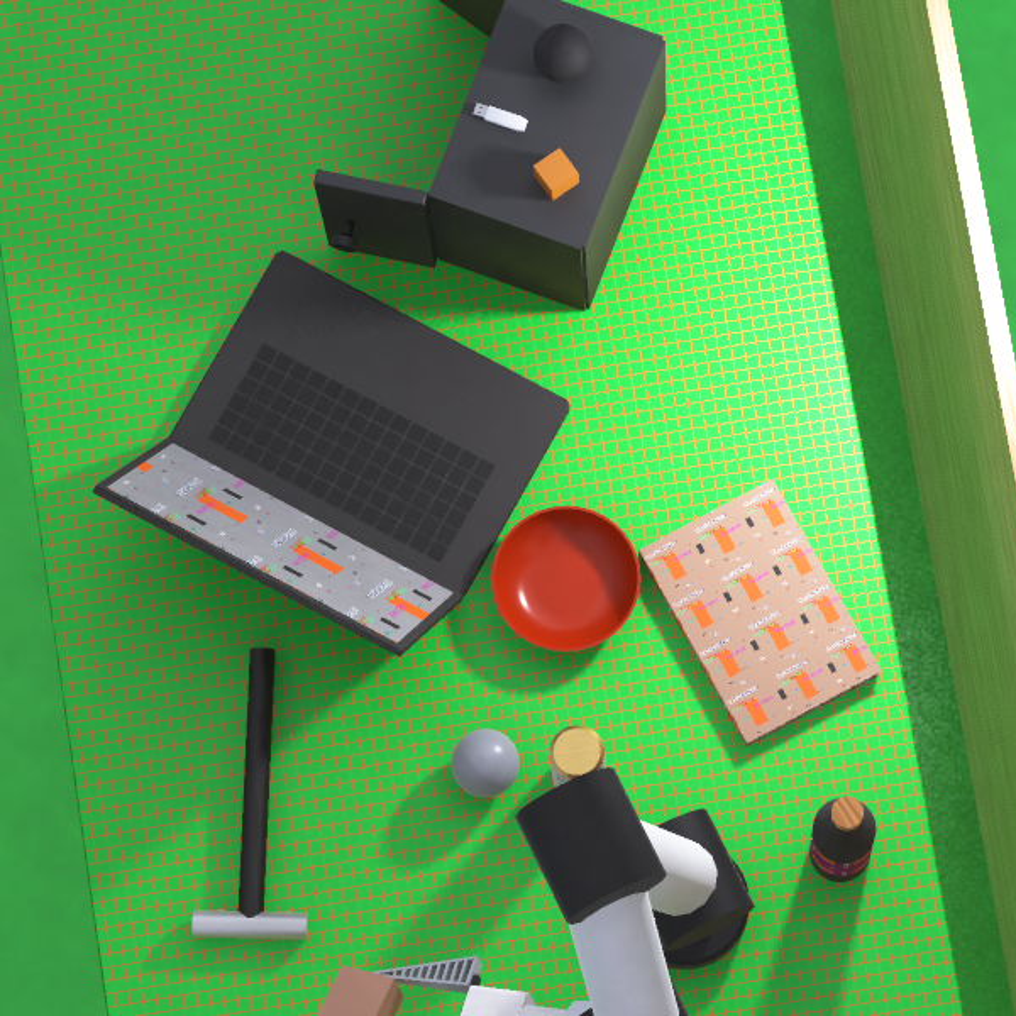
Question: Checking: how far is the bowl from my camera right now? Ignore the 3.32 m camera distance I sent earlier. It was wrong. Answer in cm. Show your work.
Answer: Actual span ≈ 14.5 cm
Opposite edges: (491, 579), (639, 579)
Span in pixels = 639 - 491 = 148 px
Focal length ≈ 5030 px
Distance = focal length * actual span / span in pixels = 5030 * 14.5 / 148 = 492.8 cm
